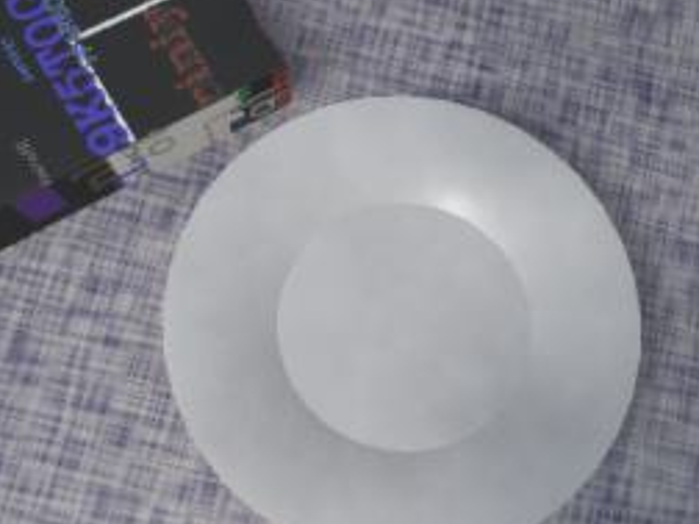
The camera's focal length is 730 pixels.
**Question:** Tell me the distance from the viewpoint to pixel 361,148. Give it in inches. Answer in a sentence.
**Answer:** It's roughly 9.2 inches from the lens.

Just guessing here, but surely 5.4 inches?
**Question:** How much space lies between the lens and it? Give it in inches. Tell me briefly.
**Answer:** Somewhere near 9.2 inches.

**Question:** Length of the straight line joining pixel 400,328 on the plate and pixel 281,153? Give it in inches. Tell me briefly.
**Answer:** About 2.5 inches, straight-line.

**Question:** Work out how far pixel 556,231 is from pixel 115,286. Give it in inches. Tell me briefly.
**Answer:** 5.4 inches or so.

